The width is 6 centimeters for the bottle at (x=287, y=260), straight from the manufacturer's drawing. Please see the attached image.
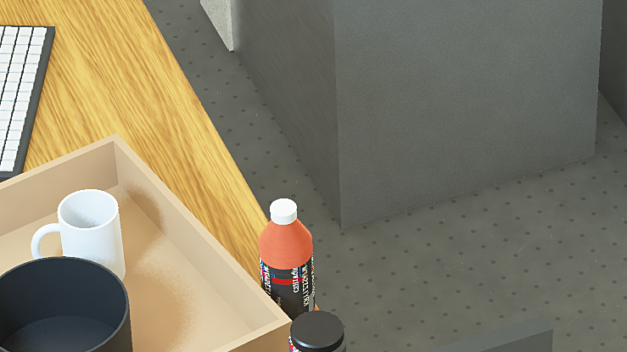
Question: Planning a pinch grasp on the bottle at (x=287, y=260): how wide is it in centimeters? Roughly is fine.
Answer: 6 centimeters

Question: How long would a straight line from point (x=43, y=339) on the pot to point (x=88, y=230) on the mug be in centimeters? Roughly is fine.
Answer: 14 centimeters

